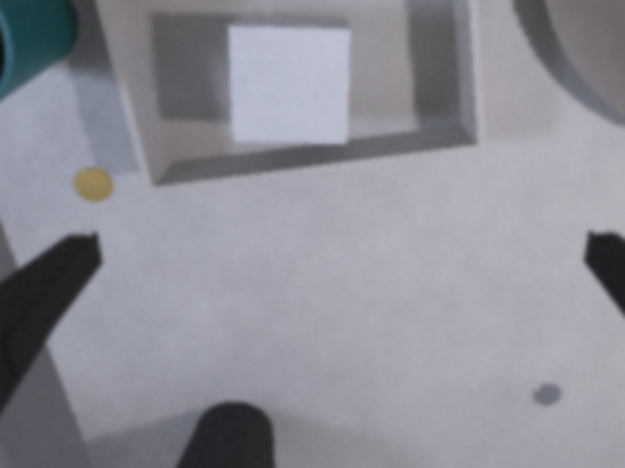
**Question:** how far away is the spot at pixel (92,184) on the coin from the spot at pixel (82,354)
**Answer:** roughly 133 mm

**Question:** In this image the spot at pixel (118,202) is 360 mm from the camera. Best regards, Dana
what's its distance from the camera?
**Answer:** 360 mm

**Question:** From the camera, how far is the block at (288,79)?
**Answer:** roughly 259 mm

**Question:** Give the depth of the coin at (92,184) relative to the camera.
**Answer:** roughly 353 mm

